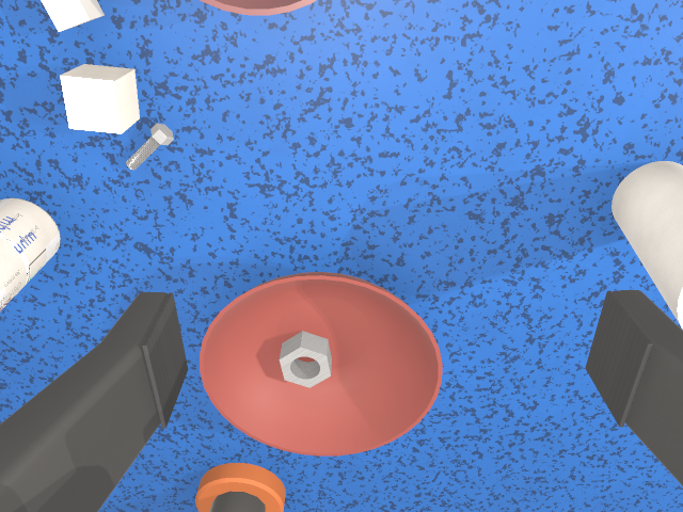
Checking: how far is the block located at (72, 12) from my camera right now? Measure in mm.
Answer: About 300 millimeters
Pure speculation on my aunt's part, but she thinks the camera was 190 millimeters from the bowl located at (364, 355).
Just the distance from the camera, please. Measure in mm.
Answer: About 448 millimeters
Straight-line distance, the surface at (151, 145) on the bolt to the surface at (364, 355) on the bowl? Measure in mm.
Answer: About 235 millimeters
